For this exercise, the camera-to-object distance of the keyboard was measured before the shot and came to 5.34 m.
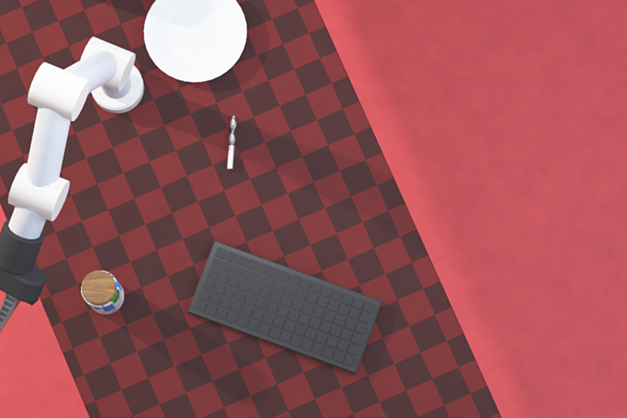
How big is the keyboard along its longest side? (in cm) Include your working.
Distance from the camera ~ 534.0 cm (from the question)
Endpoints: (201, 276), (368, 337)
Apparent size = sqrt((368 - 201)**2 + (337 - 276)**2) = 178 px
Focal length ~ 2380 px
Physical size = distance from the camera * apparent size / focal length = 534.0 * 178 / 2380 = 39.9 cm
